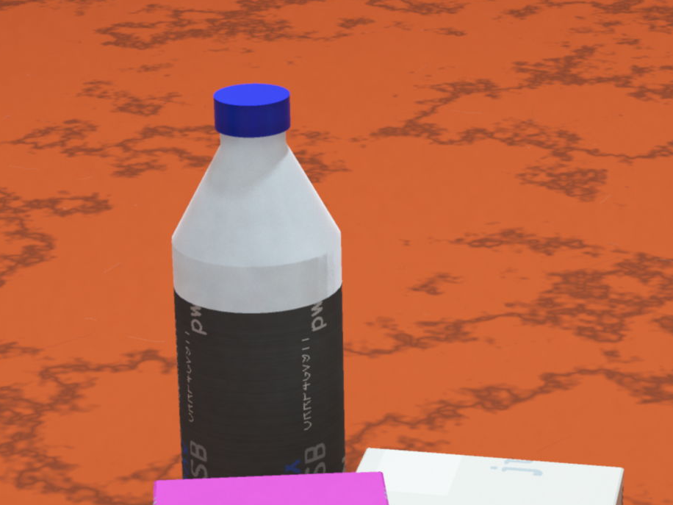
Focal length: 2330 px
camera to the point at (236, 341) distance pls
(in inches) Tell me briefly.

36 in.

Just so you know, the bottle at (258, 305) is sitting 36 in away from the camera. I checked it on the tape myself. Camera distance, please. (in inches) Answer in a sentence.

The camera is 36 in from the bottle at (258, 305).

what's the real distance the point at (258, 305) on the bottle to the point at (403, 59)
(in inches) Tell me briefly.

Straight line: 30.8 in.

